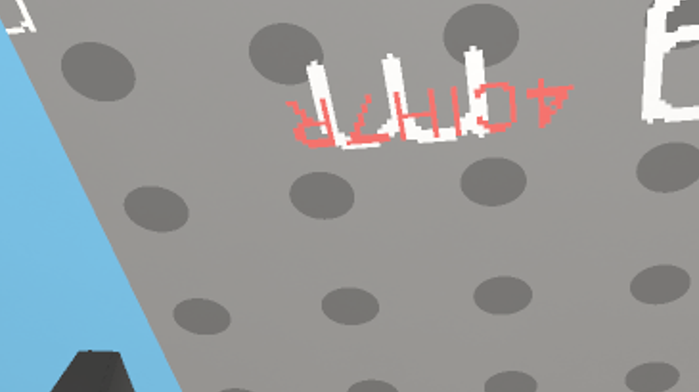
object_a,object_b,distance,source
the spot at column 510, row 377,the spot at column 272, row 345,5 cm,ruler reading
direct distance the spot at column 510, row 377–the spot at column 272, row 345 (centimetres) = 5
